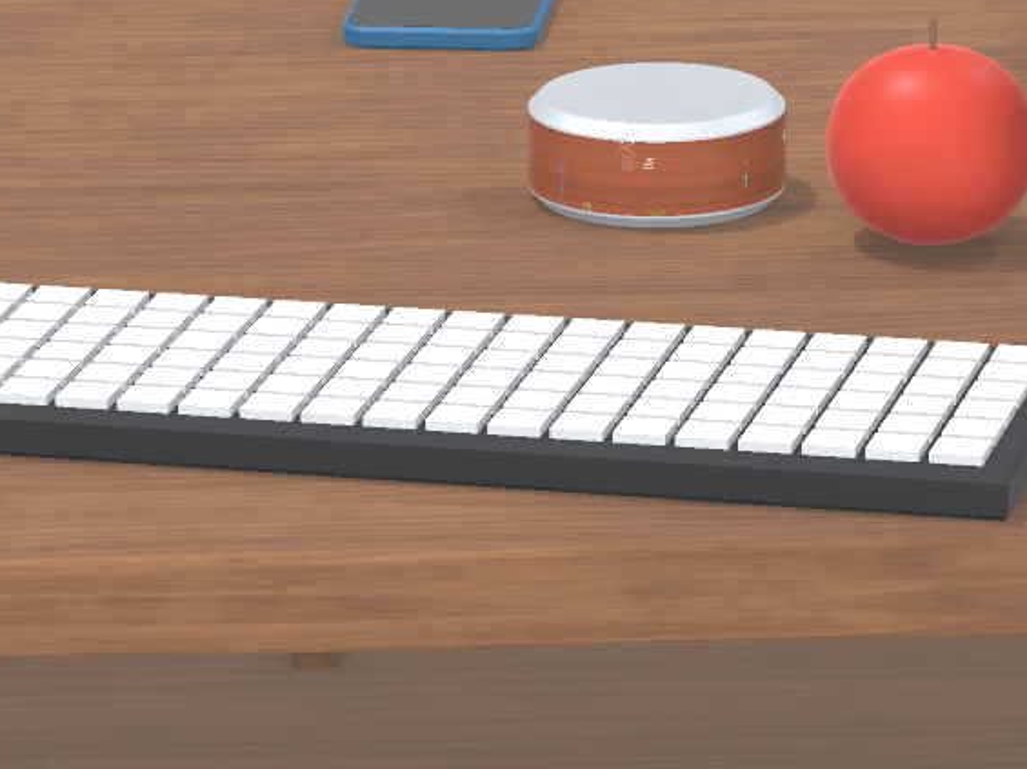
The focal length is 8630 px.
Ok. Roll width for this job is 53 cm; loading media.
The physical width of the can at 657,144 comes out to 8 cm.
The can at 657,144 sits 280 cm from the camera.
